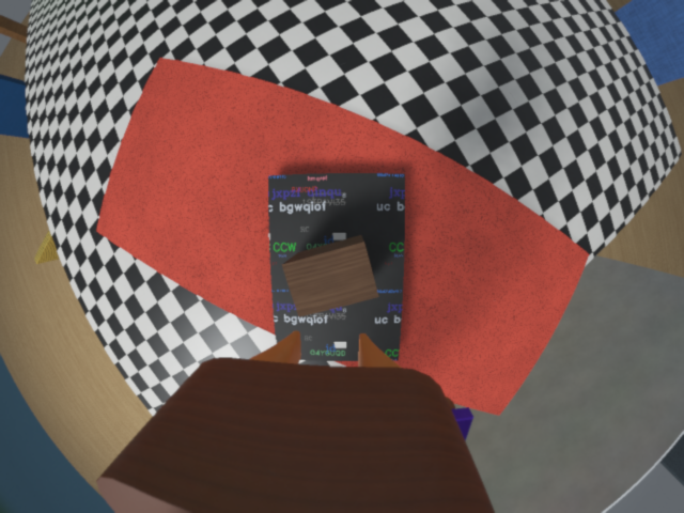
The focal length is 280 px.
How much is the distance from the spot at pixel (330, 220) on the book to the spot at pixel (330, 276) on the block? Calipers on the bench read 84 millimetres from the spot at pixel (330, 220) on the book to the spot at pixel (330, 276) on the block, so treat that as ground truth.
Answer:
84 millimetres
